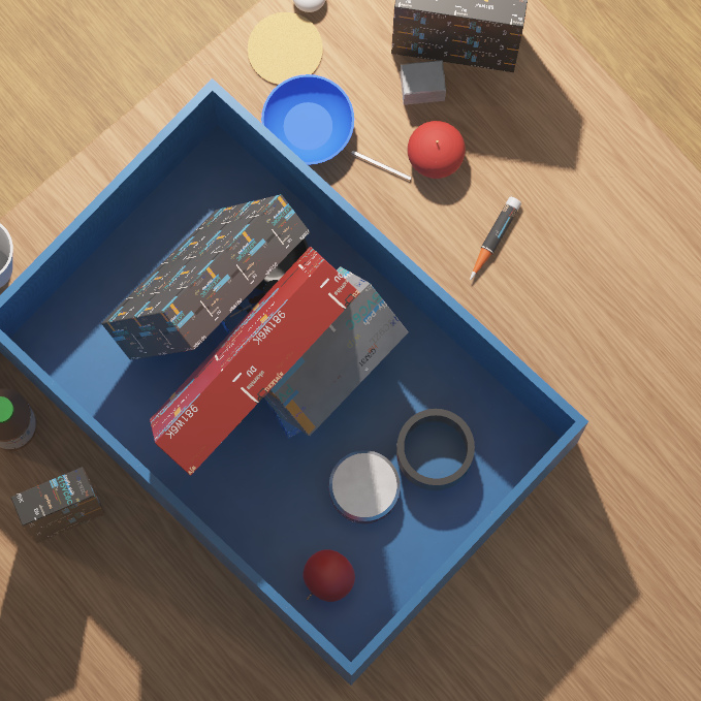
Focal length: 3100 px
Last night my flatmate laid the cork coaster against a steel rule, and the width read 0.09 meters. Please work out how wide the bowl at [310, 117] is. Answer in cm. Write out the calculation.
Depth ≈ 382.8 cm
Opposite edges: (278, 85), (344, 144)
Span in the image = √((344 - 278)² + (144 - 85)²) = 89 px
Actual span = depth · span in the image / focal length = 382.8 · 89 / 3100 = 11.0 cm
